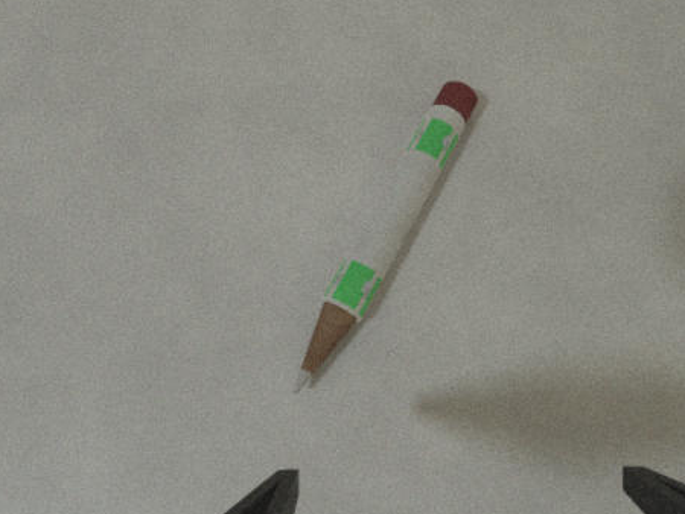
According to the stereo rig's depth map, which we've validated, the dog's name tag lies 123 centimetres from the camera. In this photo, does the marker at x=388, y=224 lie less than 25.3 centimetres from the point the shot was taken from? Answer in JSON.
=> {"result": true}
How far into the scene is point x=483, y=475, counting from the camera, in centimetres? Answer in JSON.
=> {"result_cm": 17}
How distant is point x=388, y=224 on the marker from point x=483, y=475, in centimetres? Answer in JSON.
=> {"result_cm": 8.4}
